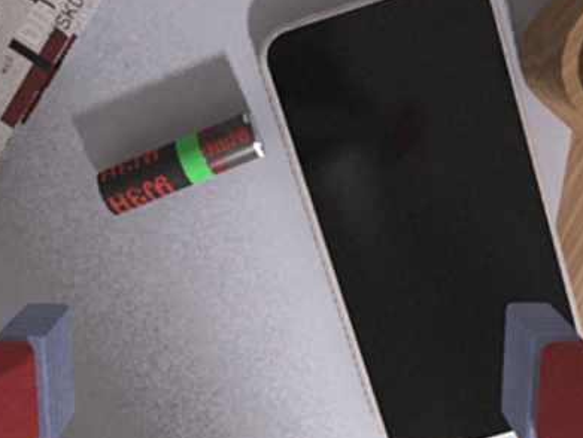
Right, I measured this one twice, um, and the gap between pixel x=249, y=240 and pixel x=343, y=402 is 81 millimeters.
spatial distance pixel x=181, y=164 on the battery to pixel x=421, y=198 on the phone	93 millimeters
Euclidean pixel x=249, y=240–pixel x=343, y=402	81 millimeters
